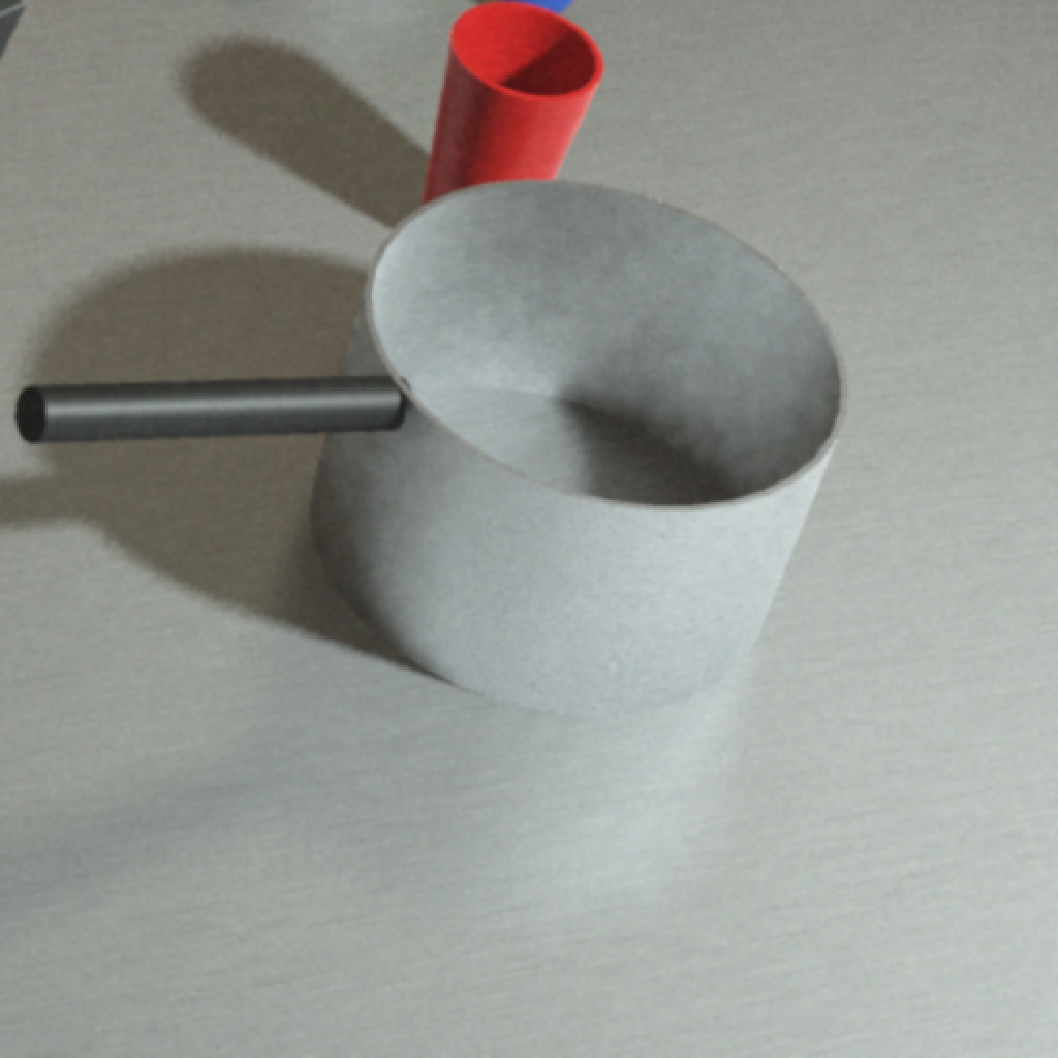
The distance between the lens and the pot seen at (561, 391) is 248 centimetres.
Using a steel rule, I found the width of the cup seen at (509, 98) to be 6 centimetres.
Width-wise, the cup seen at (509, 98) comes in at 6 centimetres.
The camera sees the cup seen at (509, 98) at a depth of 248 centimetres.
